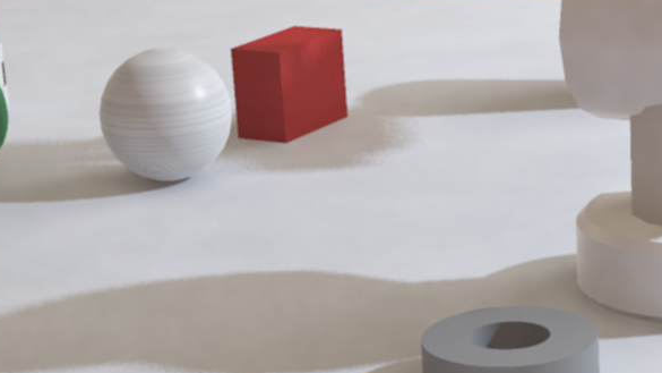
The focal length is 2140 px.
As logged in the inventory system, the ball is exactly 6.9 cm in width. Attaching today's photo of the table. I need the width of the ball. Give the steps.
Physical span ~ 6.9 cm (given)
So the width is 6.9 cm.
